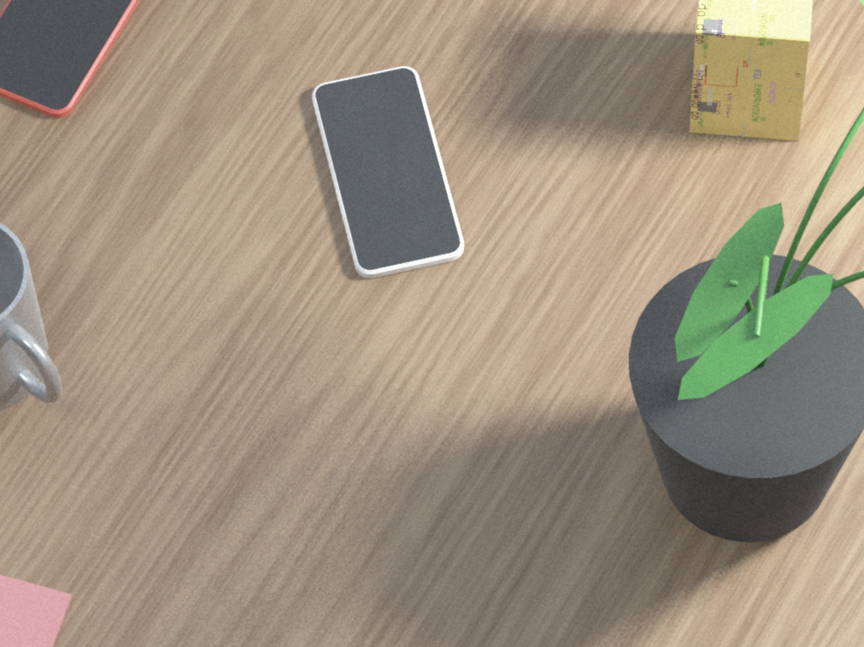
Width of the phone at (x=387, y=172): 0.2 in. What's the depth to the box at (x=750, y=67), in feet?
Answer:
about 8.1 feet
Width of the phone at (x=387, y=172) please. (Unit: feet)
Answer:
That 0.2 in doesn't fit this picture. I'd estimate 0.2 feet.
